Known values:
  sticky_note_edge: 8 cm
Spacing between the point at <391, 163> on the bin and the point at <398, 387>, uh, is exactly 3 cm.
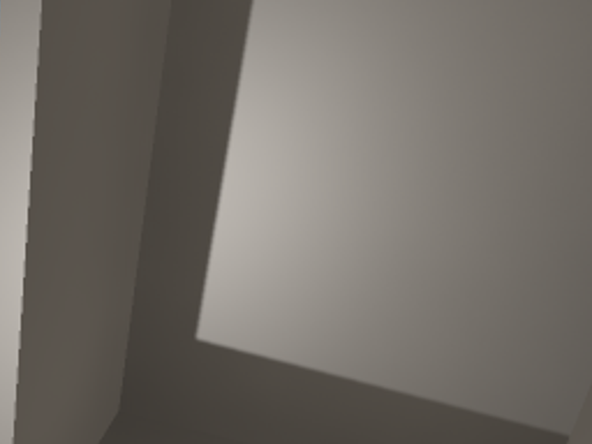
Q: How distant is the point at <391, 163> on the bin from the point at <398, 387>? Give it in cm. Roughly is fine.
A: 3 cm
